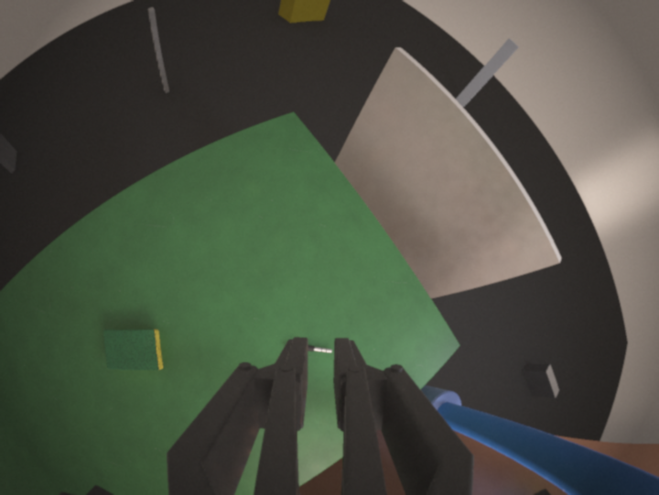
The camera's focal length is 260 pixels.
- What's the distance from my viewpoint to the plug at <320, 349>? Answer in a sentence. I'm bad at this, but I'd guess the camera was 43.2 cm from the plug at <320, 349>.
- I'd say 39.2 cm.
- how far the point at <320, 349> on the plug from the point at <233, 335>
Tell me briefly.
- Close to 13.8 cm.
